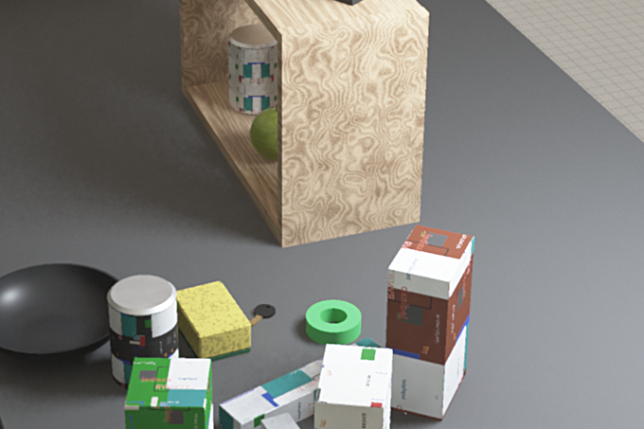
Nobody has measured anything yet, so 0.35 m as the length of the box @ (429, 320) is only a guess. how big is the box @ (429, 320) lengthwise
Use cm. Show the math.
Depth ~ 178.1 cm
Edge pixels: (421, 416), (433, 228)
Size in pixels = sqrt((433 - 421)**2 + (416 - 228)**2) = 188 px
Focal length ~ 1670 px
Physical size = depth * size in pixels / focal length = 178.1 * 188 / 1670 = 20.0 cm
